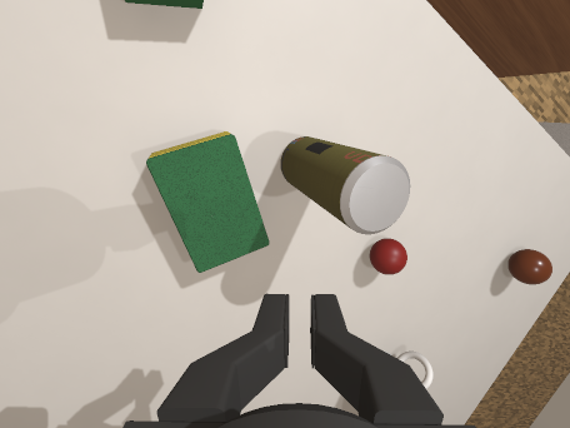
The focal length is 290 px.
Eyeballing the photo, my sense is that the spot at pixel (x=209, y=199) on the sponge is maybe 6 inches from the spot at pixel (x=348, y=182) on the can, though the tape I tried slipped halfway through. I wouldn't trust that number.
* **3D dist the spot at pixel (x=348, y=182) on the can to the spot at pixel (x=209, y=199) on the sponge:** 5 inches
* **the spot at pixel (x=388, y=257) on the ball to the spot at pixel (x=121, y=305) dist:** 11.3 inches
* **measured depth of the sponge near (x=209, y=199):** 9.6 inches
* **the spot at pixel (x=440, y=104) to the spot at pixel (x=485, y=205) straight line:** 7.2 inches
